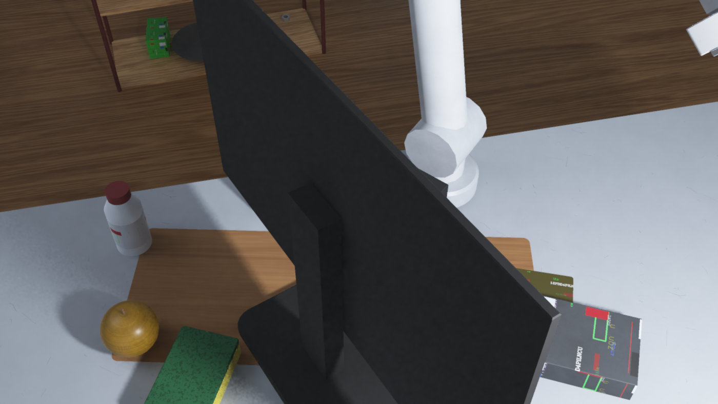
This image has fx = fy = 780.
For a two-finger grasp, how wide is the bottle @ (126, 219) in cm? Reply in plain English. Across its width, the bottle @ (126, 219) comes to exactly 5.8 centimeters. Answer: The width of the bottle @ (126, 219) is 5.8 centimeters.
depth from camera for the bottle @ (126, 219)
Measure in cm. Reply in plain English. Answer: The camera is separated from the bottle @ (126, 219) by 125.8 centimeters.
